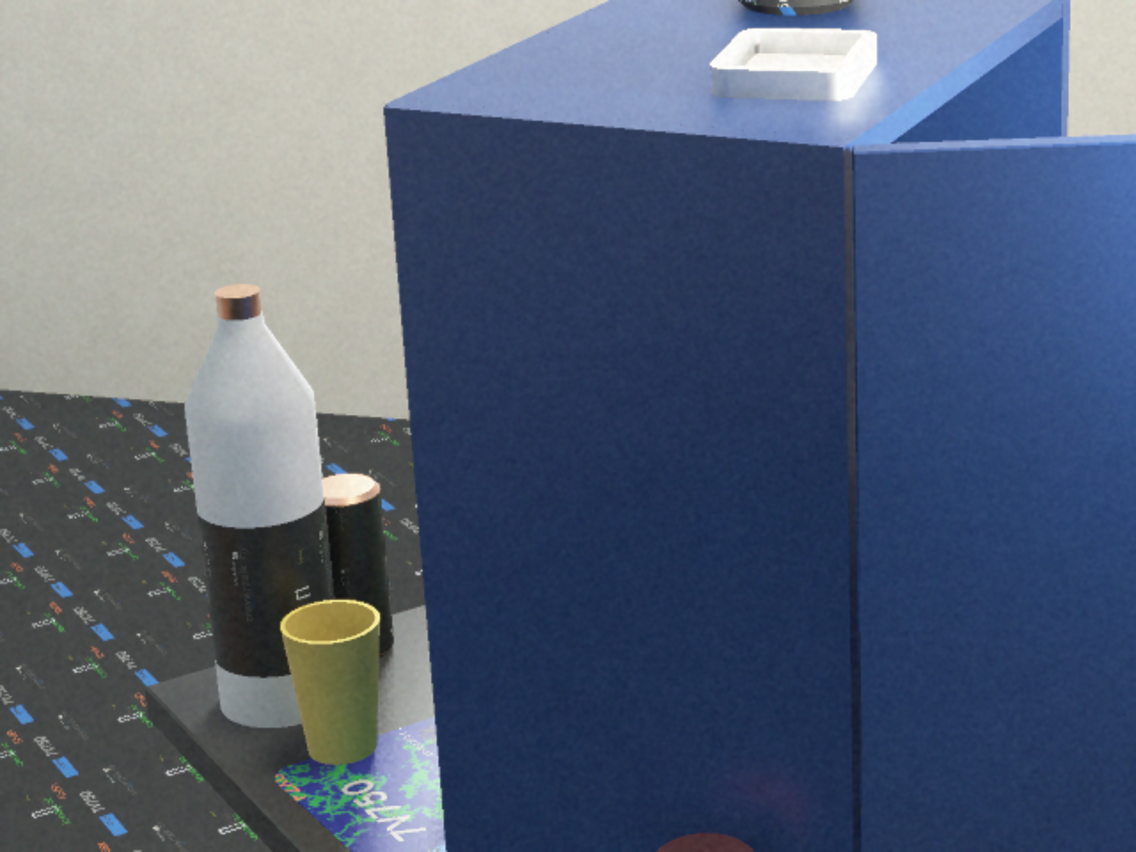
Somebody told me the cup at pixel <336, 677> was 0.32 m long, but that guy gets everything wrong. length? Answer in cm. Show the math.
Distance from the camera ~ 170.8 cm
Edge pixels: (330, 600), (330, 764)
Span in the image = 764 - 600 = 164 px
Focal length ~ 2480 px
True span = distance from the camera * span in the image / focal length = 170.8 * 164 / 2480 = 11.3 cm
